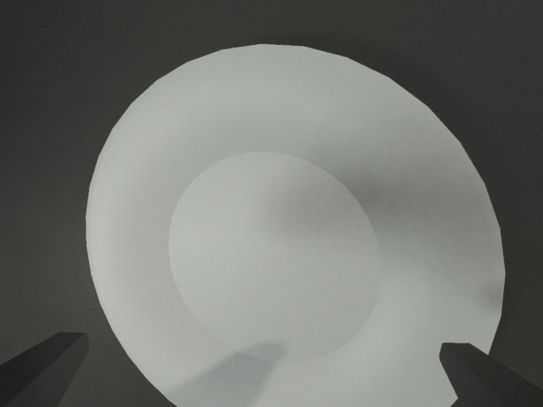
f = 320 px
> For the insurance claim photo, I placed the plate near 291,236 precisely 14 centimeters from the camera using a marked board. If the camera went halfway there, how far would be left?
7 centimeters
